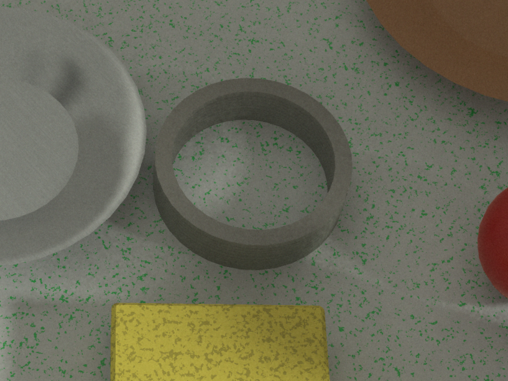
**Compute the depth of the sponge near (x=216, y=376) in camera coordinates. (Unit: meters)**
0.576 meters

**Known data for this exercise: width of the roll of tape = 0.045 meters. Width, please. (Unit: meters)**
0.045 meters

